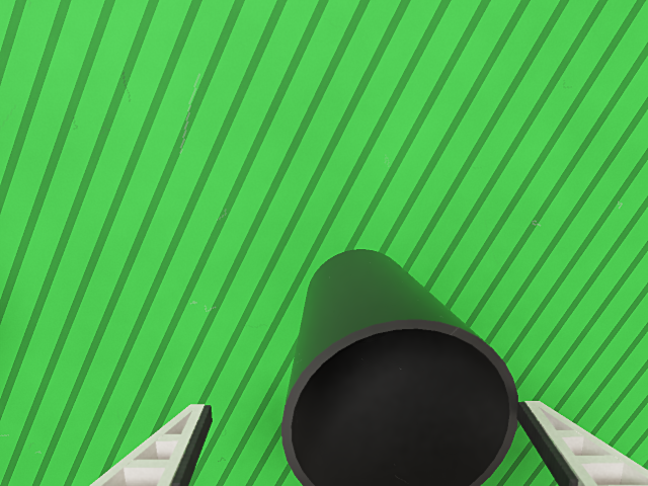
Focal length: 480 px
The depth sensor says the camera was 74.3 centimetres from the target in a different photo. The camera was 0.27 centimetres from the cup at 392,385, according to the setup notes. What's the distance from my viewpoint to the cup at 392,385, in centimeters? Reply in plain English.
It looks closer to 20.9 centimetres, so I'd double-check that 0.27 centimetres.

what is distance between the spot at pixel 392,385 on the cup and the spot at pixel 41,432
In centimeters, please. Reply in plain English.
The distance is about 18.3 centimetres.

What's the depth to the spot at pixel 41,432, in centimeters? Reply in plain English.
It's roughly 24.7 centimetres from the lens.

